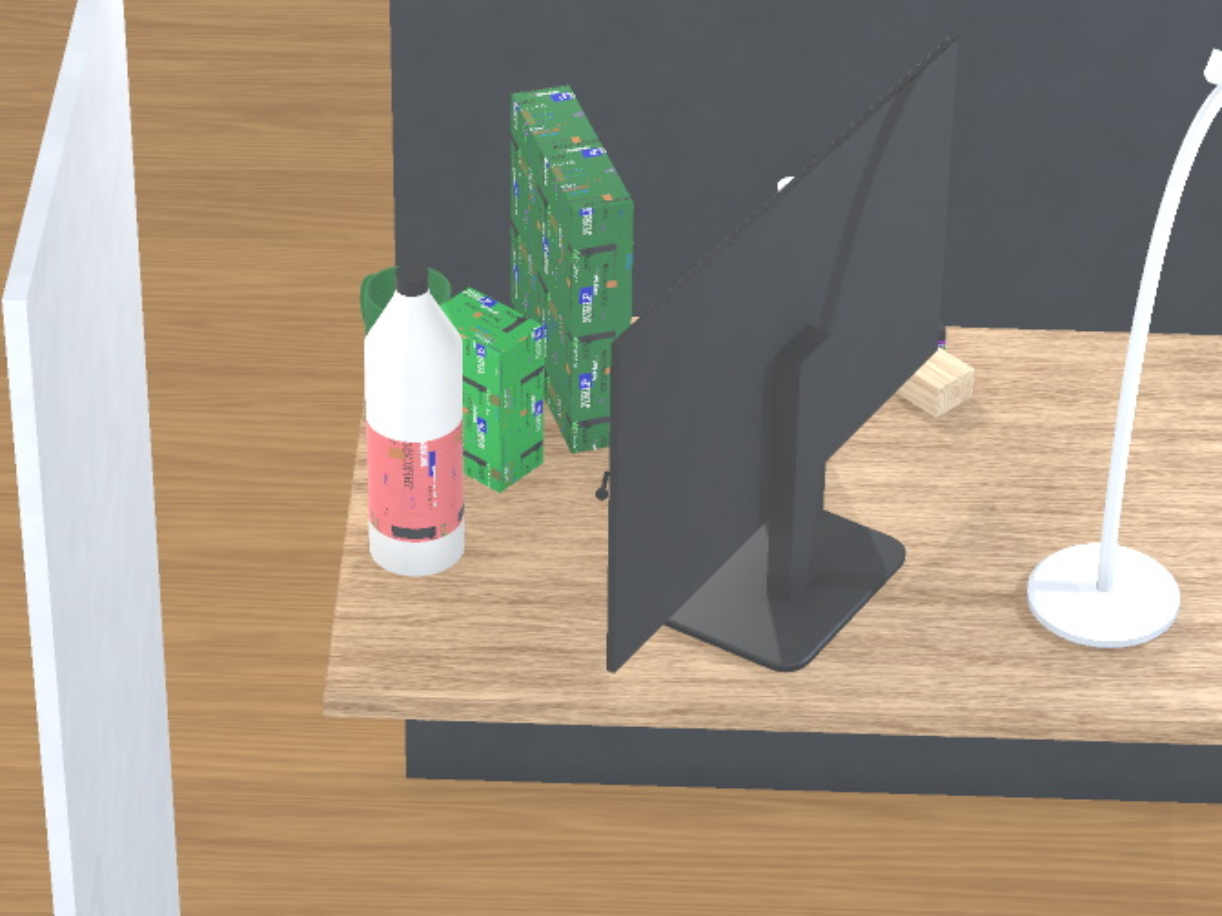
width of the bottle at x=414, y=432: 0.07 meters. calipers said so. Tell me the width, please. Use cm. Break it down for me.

Actual span ≈ 7.0 cm (from the question)
Answer: 7.0 cm
